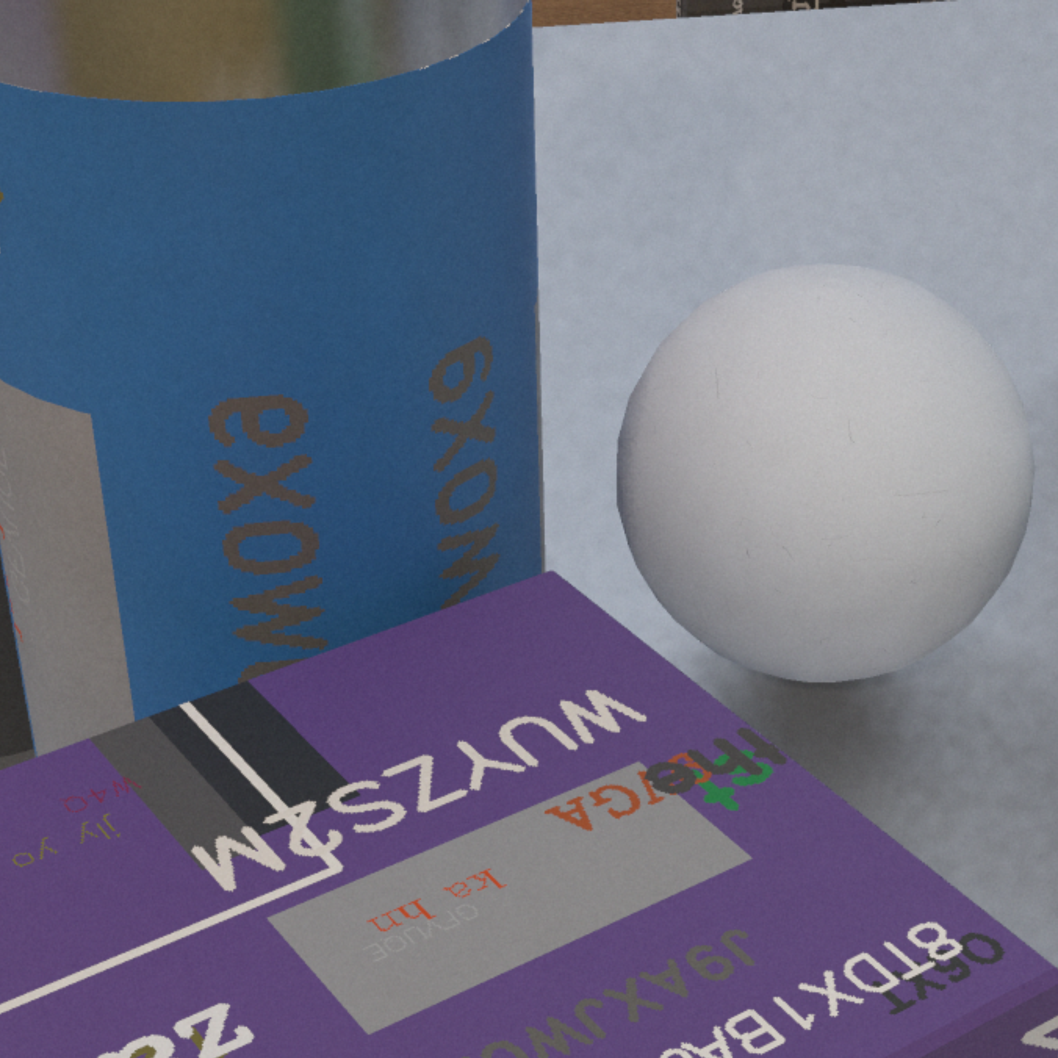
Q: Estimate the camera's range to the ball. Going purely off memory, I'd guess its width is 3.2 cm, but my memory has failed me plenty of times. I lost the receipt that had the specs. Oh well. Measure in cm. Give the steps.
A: Real size ≈ 4.6 cm
Edge pixels: (617, 473), (1033, 473)
Size in the image = 1033 − 617 = 416 px
Focal length ≈ 2330 px
Distance = focal length × real size / size in the image = 2330 × 4.6 / 416 = 25.8 cm
